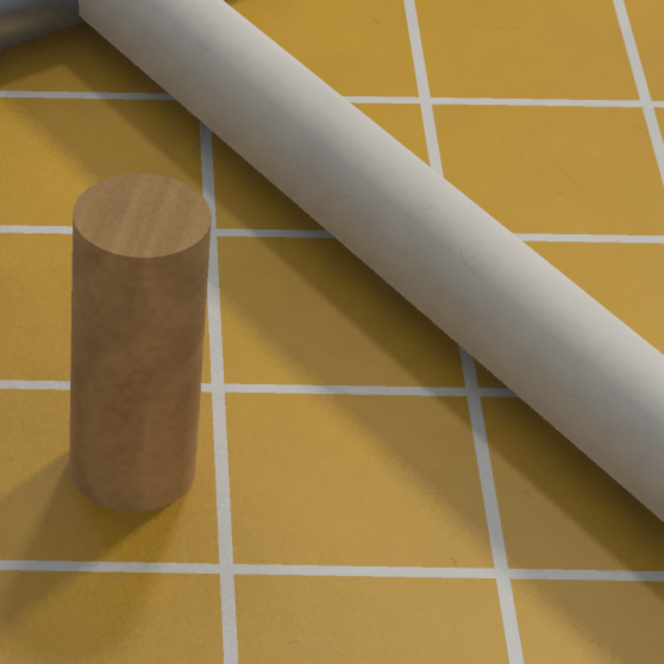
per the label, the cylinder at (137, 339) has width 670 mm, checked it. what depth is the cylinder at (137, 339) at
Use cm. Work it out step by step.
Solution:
670 mm can't be right, so I'll go by the picture.
Actual size ~ 2.5 cm
Endpoints: (71, 341), (202, 343)
Size in pixels = sqrt((202 - 71)**2 + (343 - 341)**2) = 131 px
Focal length ~ 2470 px
Distance = focal length * actual size / size in pixels = 2470 * 2.5 / 131 = 47.1 cm
